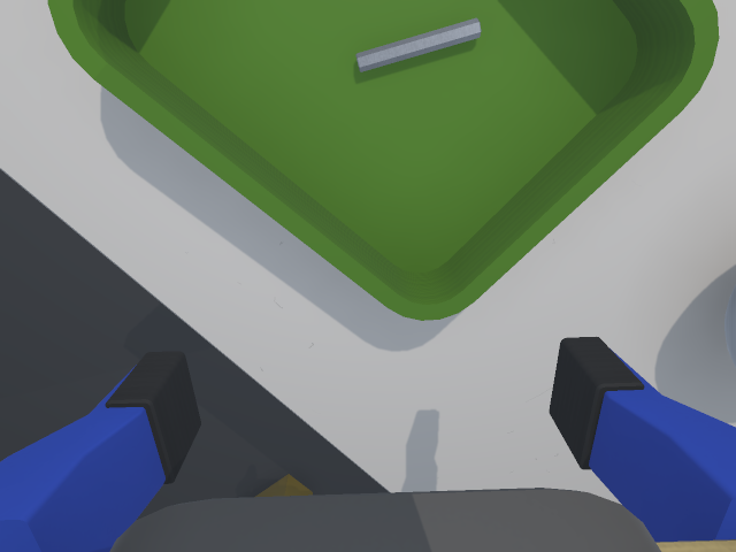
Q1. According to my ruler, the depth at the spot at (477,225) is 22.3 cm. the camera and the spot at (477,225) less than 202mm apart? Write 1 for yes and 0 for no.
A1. 0

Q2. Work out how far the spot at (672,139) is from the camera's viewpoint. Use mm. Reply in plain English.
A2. 210mm from the camera.

